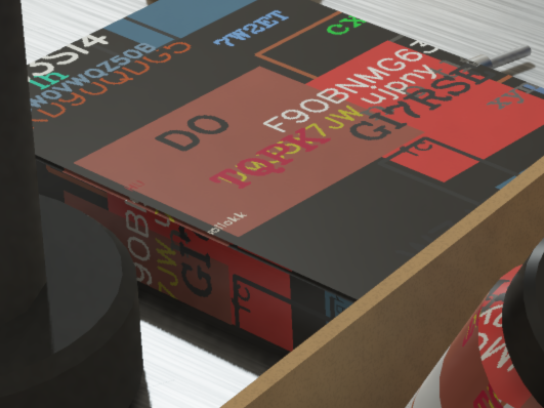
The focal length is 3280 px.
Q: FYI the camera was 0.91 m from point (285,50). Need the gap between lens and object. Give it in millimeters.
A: 910 mm.
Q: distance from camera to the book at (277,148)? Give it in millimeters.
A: 861 mm.
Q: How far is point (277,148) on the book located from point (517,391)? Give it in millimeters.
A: 249 mm.
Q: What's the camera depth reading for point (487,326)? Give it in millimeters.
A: 632 mm.
